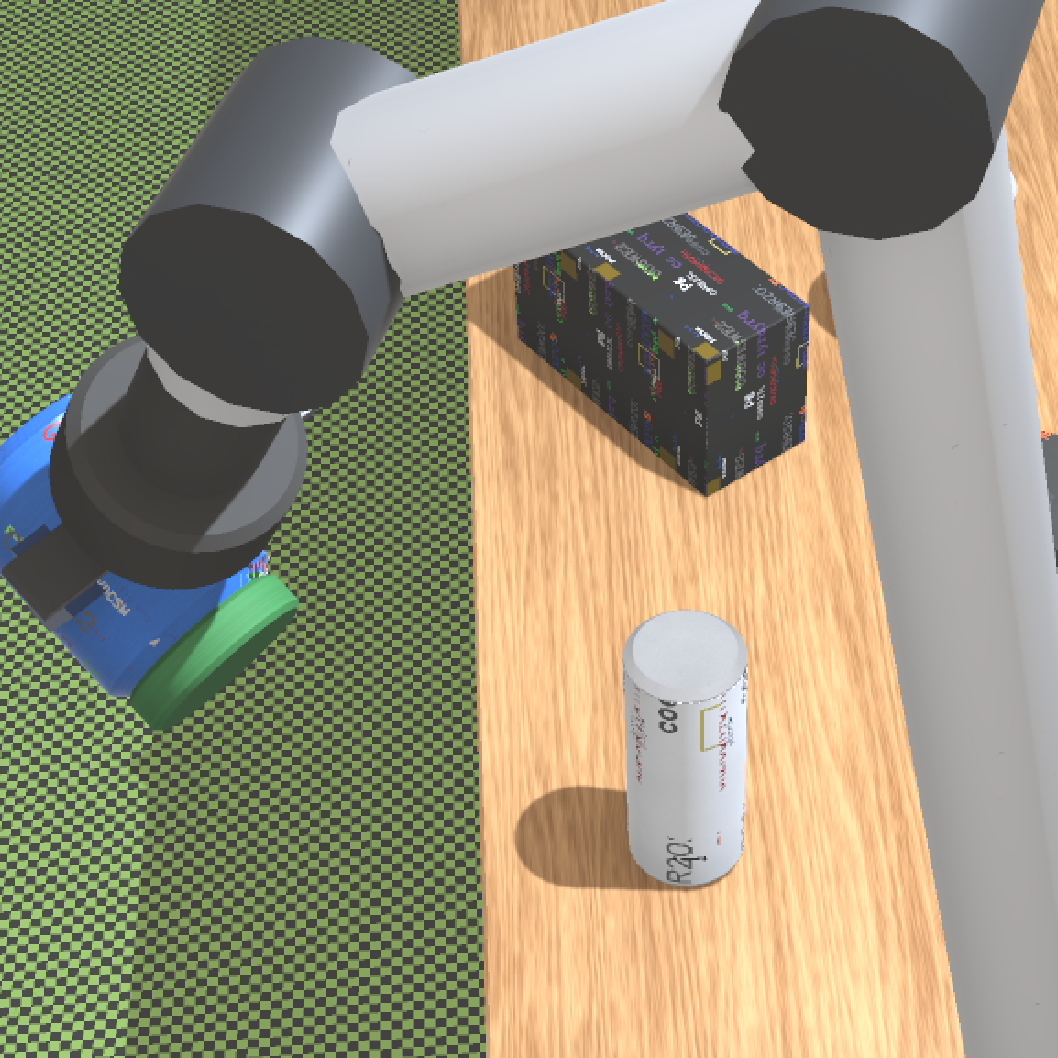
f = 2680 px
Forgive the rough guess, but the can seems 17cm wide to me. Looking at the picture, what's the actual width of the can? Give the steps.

Depth ≈ 115.9 cm
Edge pixels: (626, 748), (745, 748)
Size in the image = 745 - 626 = 119 px
Actual size = depth · size in the image / focal length = 115.9 · 119 / 2680 = 5.1 cm
